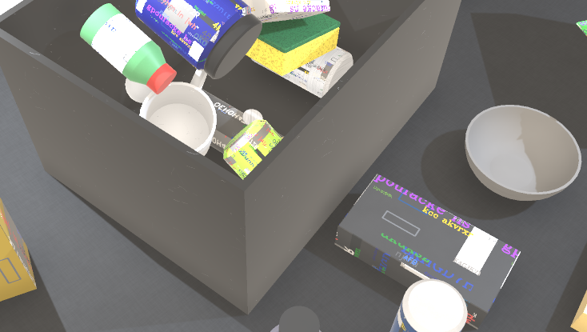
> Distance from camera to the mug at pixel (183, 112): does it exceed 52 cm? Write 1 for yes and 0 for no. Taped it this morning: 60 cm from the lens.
1
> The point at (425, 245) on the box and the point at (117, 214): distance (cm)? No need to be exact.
26
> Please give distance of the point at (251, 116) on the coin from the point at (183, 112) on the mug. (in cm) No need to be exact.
6
